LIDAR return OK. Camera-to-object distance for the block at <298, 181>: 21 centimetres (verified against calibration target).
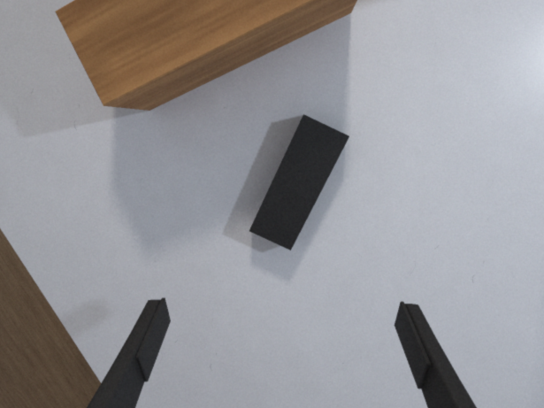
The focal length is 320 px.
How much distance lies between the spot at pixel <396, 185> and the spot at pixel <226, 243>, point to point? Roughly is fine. 13 centimetres.
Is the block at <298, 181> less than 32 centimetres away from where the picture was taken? Yes.
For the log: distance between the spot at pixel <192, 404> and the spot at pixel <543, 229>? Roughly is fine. 31 centimetres.
